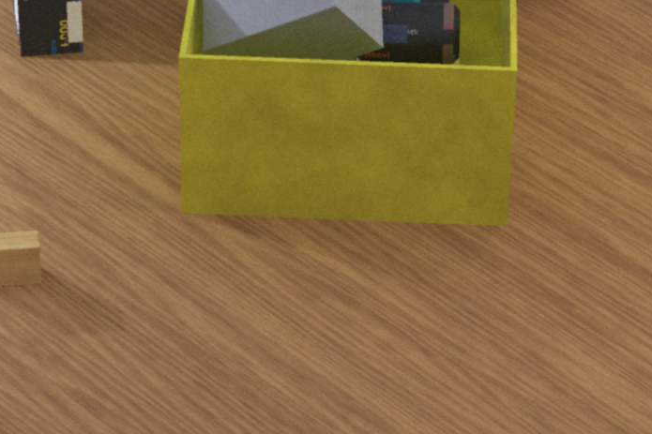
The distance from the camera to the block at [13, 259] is 8 ft.
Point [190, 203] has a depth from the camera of 8 ft.
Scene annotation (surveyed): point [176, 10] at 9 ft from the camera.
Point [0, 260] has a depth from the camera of 8 ft.
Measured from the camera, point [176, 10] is 9 ft away.
